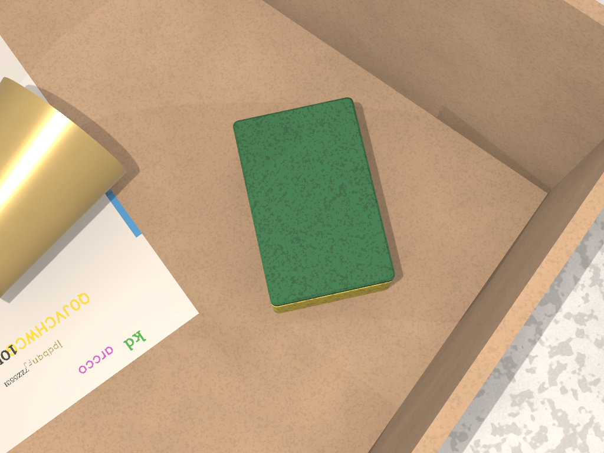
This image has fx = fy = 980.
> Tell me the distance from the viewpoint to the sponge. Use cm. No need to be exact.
roughly 44 centimetres
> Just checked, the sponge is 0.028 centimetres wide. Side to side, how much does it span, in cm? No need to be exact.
Roughly 6 centimetres. The 0.028 centimetres figure must have the wrong number or unit.
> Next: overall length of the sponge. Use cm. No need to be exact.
roughly 9 centimetres
